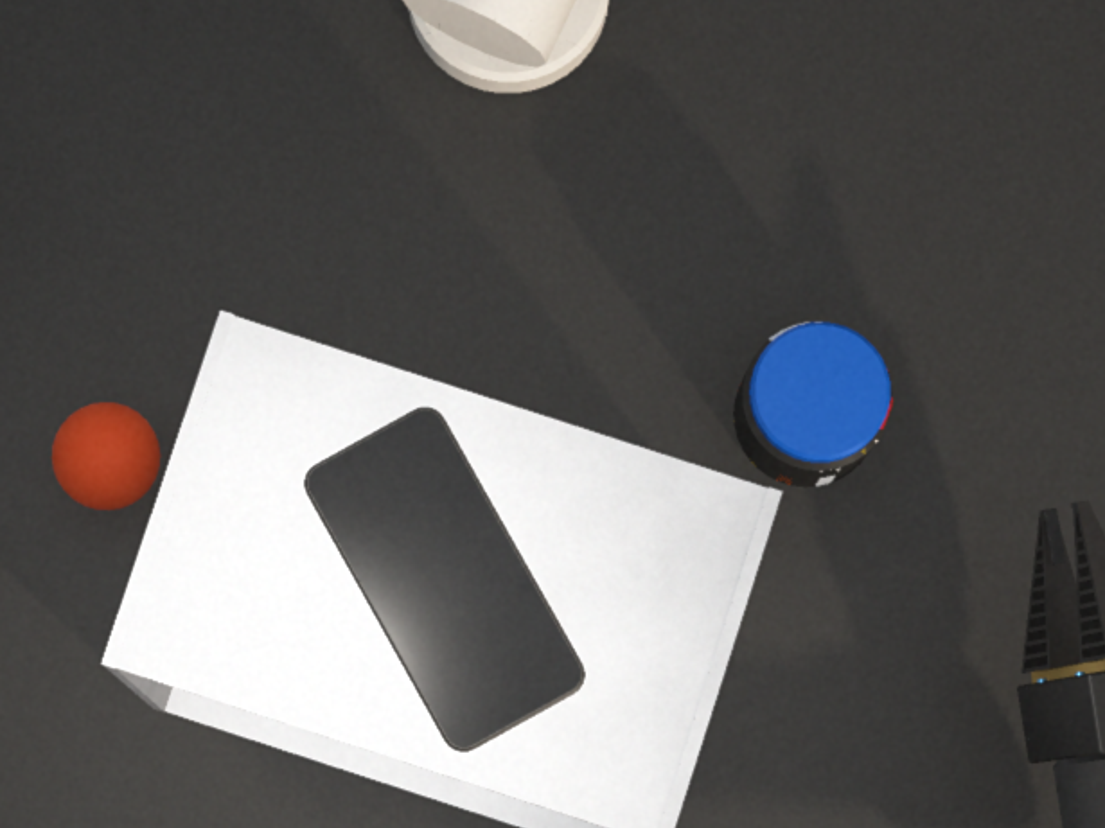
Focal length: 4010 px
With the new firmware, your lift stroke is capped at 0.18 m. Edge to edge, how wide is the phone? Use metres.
I'd put it at 0.07 m.

